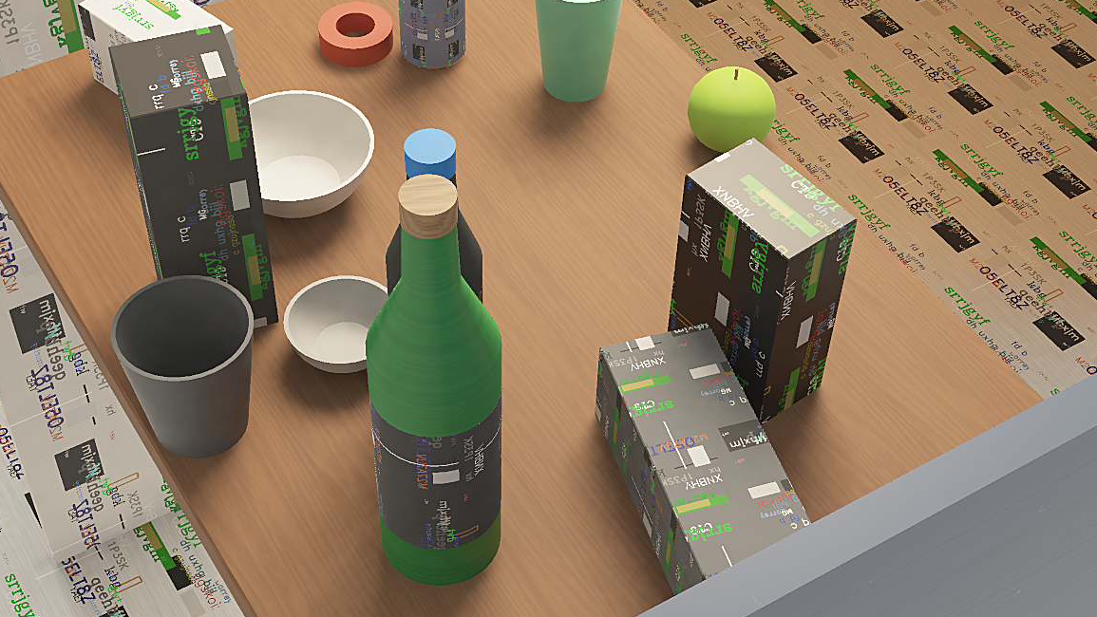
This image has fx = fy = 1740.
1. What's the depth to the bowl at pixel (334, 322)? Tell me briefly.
About 48in.
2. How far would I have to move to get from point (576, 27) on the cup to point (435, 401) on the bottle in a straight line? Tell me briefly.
~18in
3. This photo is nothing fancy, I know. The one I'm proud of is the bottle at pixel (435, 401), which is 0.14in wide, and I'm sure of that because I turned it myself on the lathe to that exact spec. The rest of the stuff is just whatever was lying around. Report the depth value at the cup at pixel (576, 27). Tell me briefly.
52in.
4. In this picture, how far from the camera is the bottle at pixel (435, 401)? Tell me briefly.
Somewhere near 37in.
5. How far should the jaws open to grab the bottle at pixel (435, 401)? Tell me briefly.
About 3in, going by the photo. Is 0.14in a typo?
